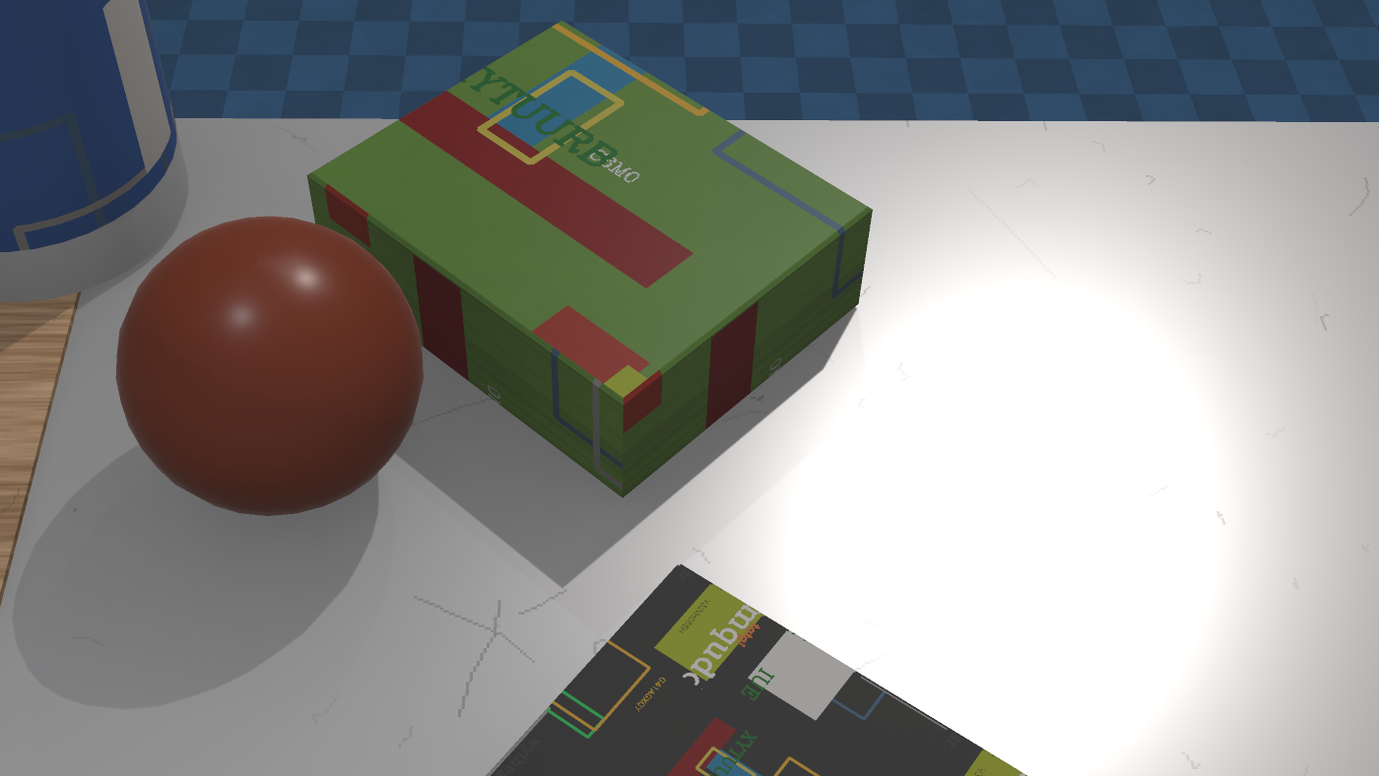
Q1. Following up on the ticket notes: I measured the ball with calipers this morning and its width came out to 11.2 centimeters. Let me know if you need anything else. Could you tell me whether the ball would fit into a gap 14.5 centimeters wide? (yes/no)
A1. yes

